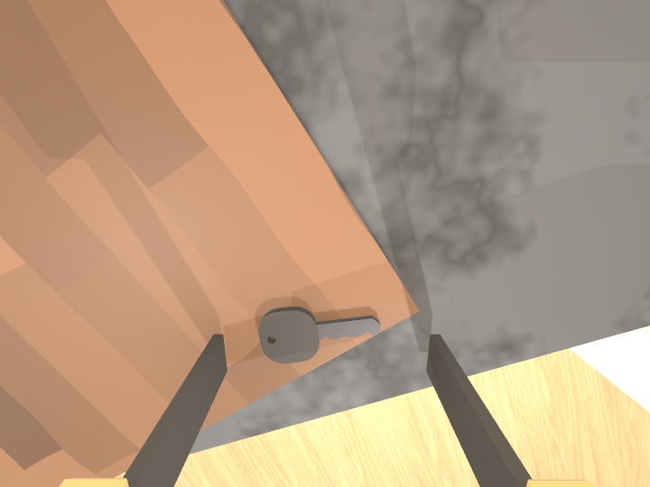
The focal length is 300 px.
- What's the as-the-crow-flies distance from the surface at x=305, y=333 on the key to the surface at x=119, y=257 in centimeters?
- 8.4 centimeters
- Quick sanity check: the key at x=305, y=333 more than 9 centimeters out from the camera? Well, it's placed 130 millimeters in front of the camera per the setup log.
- yes
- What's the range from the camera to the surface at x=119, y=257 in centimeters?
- 12.6 centimeters
